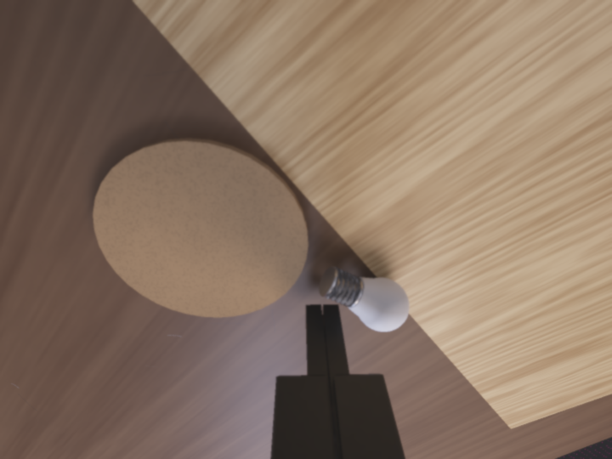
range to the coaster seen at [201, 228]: 4.6 inches
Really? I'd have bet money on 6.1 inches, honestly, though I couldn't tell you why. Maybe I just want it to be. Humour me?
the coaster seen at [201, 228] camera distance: 4.6 inches
